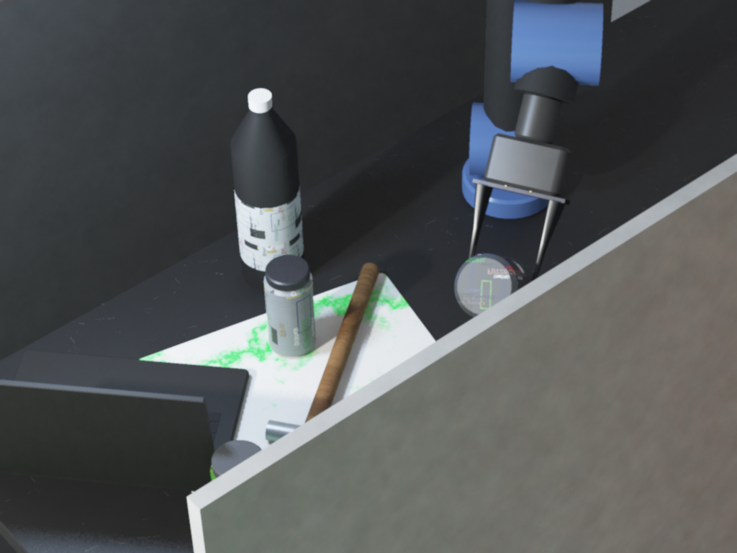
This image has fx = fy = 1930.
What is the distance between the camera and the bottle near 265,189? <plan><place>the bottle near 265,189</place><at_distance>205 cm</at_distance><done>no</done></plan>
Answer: ~256 cm
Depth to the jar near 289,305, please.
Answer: ~252 cm
